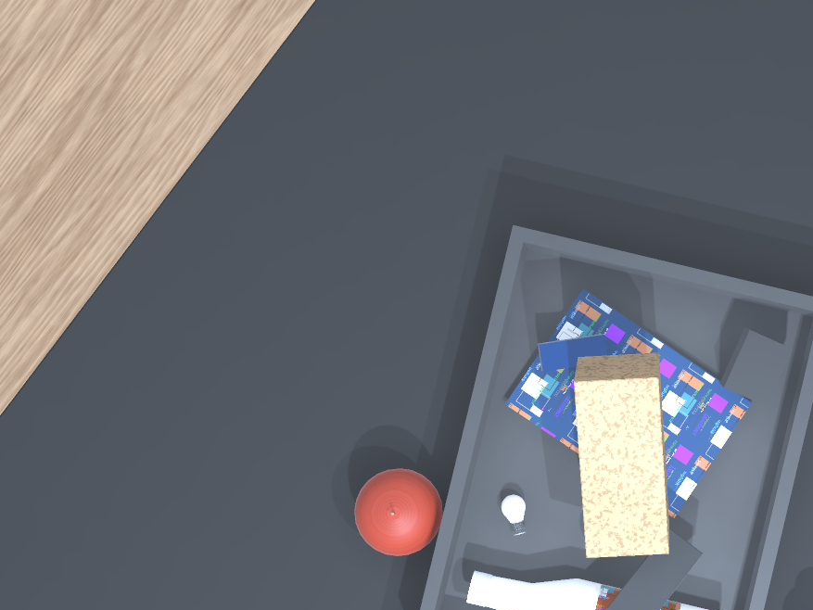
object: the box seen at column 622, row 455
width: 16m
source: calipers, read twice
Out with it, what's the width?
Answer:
I think there's been a mix-up: it looks like 0.07m, not 16m.
